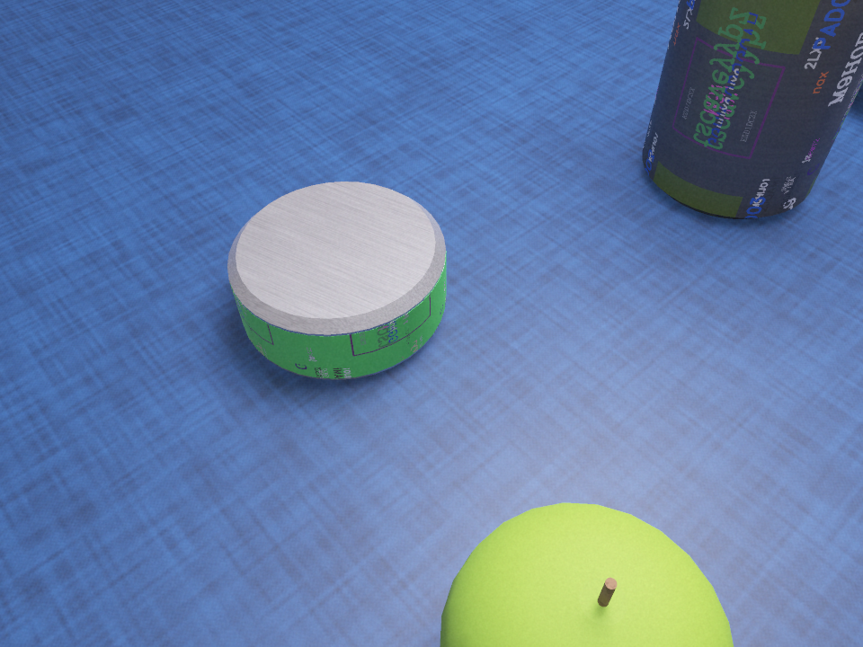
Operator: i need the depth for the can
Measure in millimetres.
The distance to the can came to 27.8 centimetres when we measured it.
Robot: 278
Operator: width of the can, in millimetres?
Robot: 84
